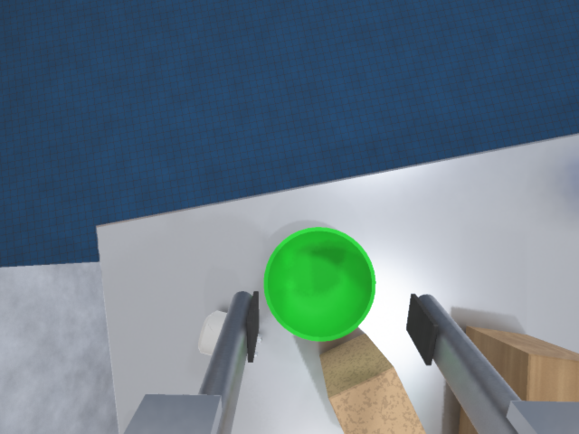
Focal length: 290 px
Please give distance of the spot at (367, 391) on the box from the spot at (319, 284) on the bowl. 0.087m.
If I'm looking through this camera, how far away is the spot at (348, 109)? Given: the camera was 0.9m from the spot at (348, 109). 0.9m.
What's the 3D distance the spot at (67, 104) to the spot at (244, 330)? 1.137m.
